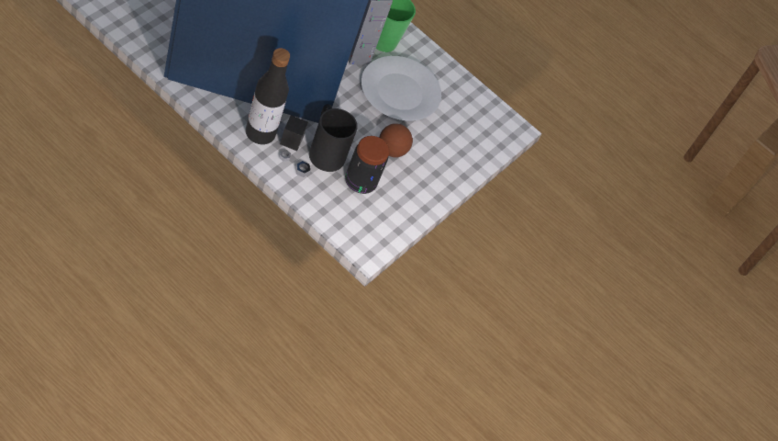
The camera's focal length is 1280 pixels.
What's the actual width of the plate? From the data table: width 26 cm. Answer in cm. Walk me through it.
Actual size = 26.0 cm (as stated)
There's nothing to calculate: the width is 26.0 cm.
